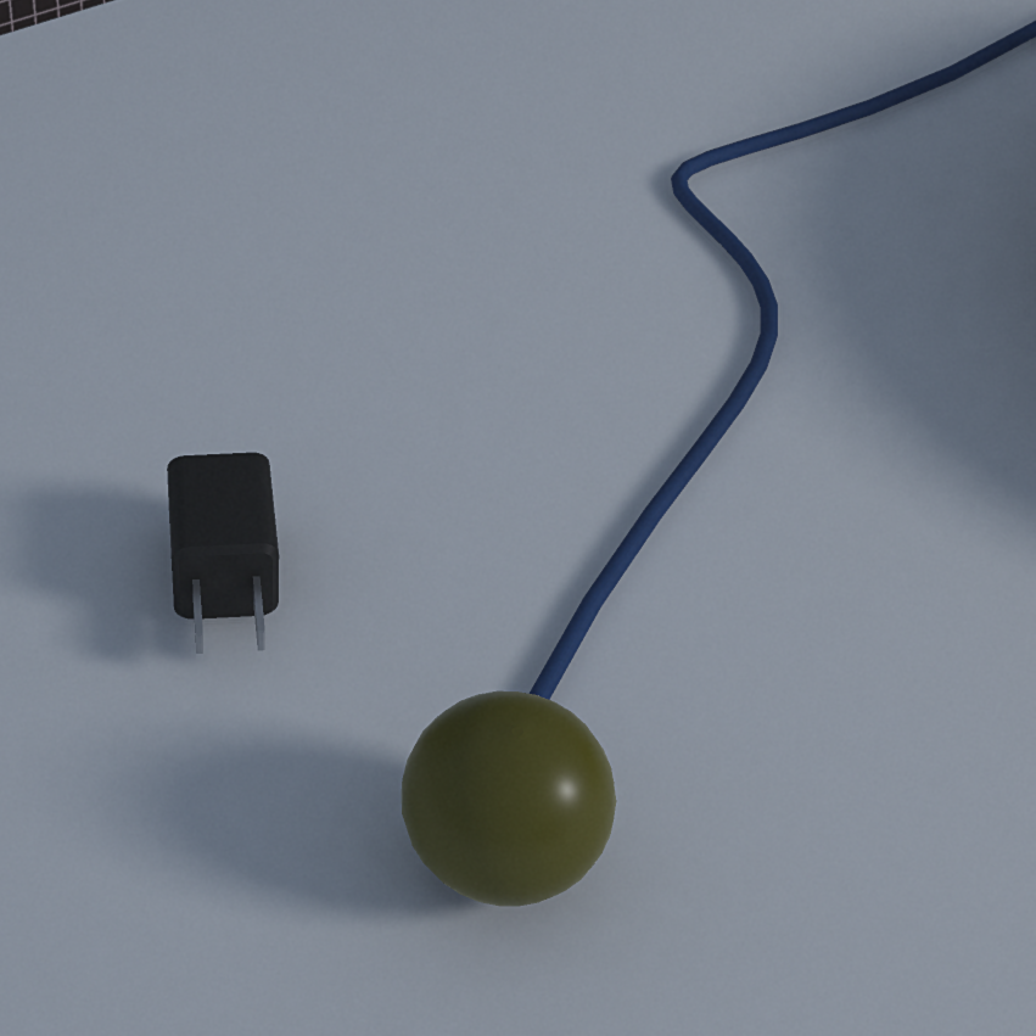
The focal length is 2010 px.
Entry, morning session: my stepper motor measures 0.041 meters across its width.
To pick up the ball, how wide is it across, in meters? 0.039
